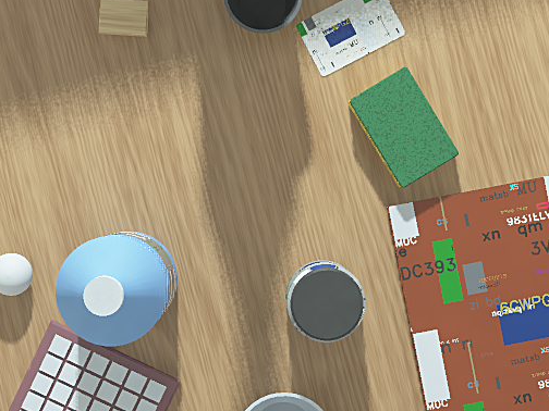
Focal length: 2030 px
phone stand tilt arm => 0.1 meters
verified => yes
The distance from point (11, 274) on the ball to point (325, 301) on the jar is 0.29 meters.
